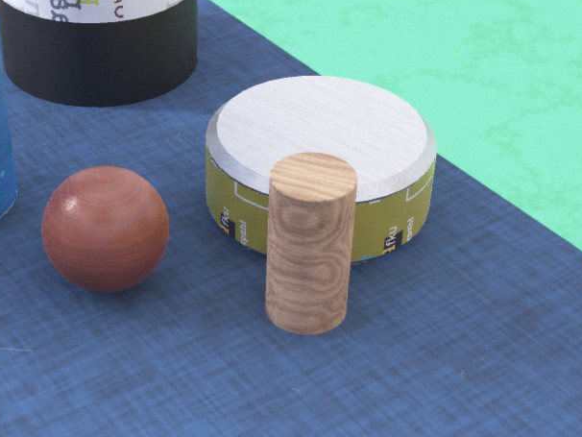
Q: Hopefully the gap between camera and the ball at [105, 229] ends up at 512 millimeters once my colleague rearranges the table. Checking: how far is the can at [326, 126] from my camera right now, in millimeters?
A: 427 millimeters, roughly.
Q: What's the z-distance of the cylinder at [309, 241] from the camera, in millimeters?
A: It's roughly 363 millimeters from the lens.
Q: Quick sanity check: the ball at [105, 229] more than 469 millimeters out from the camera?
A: no
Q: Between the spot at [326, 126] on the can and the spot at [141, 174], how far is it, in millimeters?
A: They're about 81 millimeters apart.
